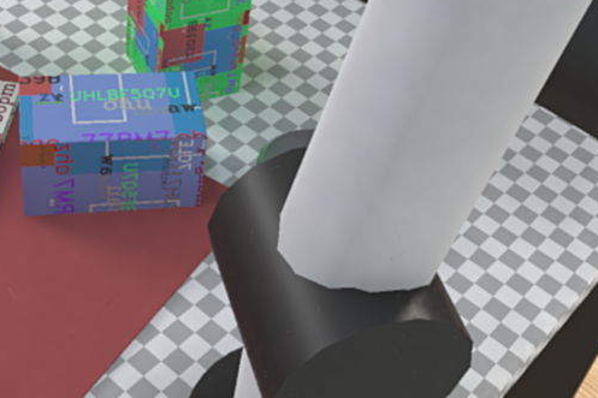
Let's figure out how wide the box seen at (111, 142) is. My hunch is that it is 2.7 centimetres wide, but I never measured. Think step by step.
Distance: about 71.2 cm
Edges: (20, 146), (205, 139)
Span in the image = sqrt((205 - 20)^2 + (146 - 139)^2) = 185 px
Focal length: about 1060 px
True span = distance * span in the image / focal length = 71.2 * 185 / 1060 = 12.4 cm
